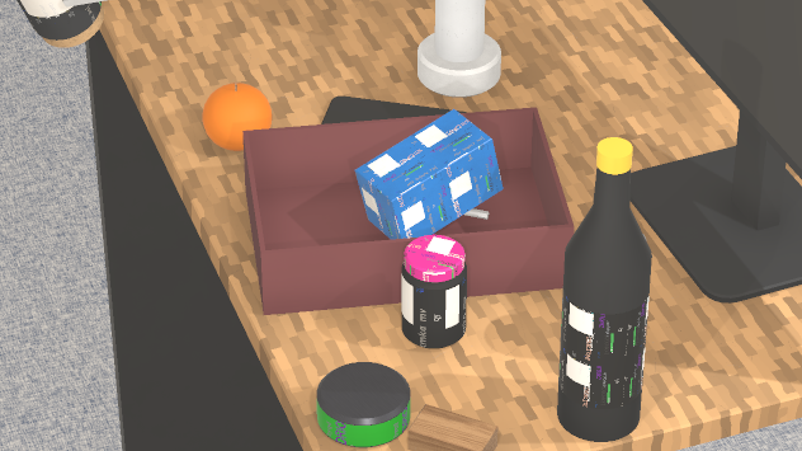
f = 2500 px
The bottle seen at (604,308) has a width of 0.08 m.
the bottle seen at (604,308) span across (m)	0.08
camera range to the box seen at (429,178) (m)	2.63
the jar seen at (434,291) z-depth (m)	2.5
